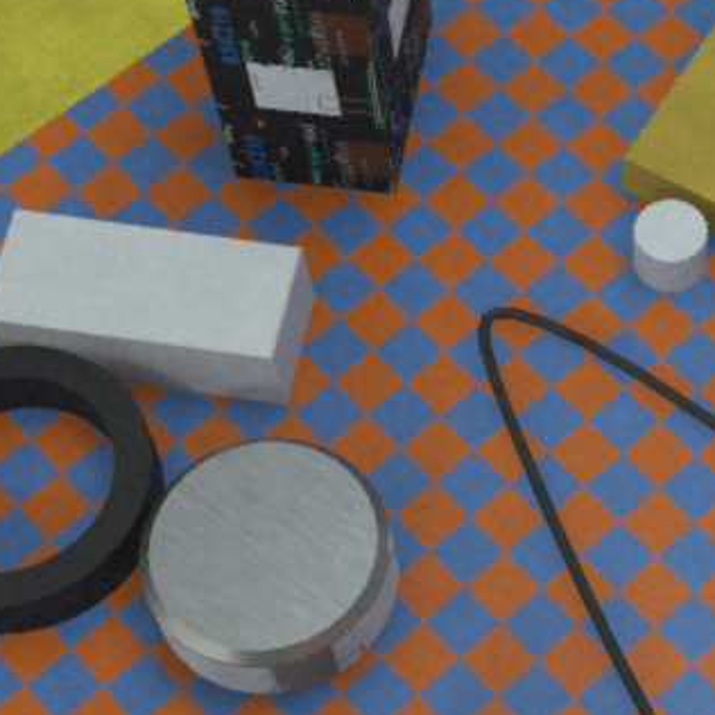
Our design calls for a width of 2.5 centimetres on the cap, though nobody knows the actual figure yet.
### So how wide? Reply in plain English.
Approximately 2.6 centimetres.

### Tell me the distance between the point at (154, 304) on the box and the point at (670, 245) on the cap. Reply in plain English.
roughly 18.8 centimetres

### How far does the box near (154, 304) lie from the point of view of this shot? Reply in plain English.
That's 77.3 centimetres.

